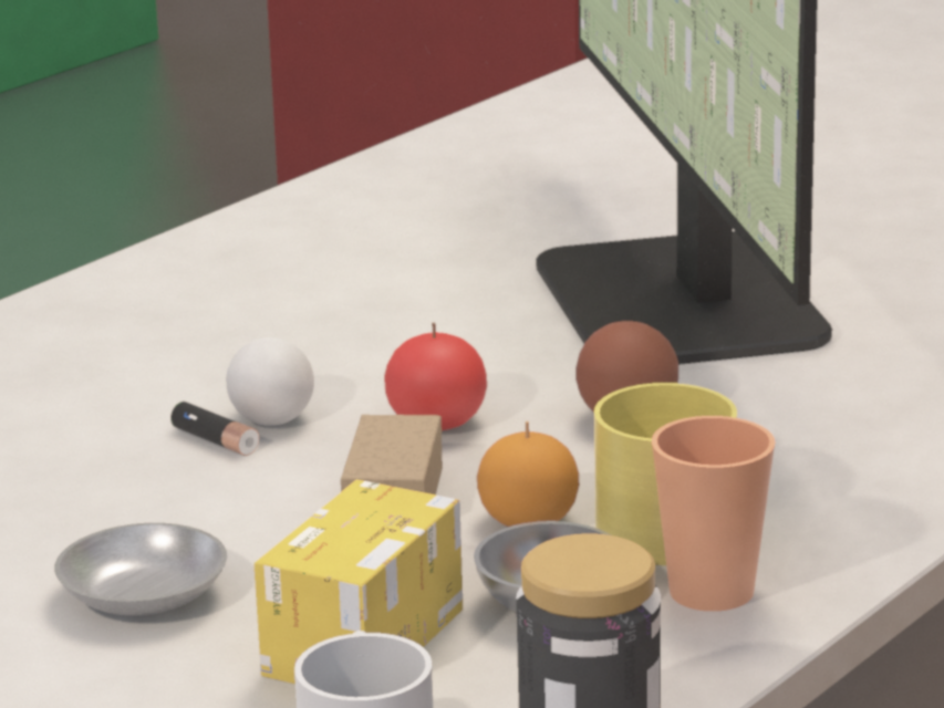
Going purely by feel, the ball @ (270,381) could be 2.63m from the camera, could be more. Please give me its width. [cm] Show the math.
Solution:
Distance ≈ 178.1 cm
Edges: (226, 381), (313, 381)
Size in the image = 313 - 226 = 87 px
Focal length ≈ 2790 px
True size = distance × size in the image / focal length = 178.1 × 87 / 2790 = 5.6 cm
